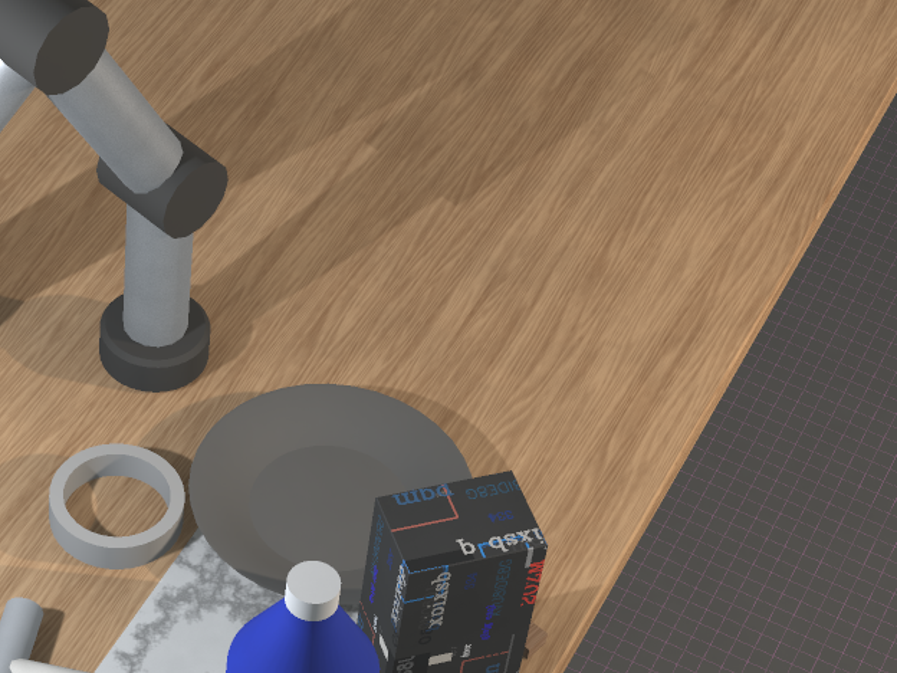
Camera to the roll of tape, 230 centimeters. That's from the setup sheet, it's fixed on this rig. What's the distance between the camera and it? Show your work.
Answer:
Distance = 230.0 cm, as given
No estimate is needed, so the answer is 230.0 cm.
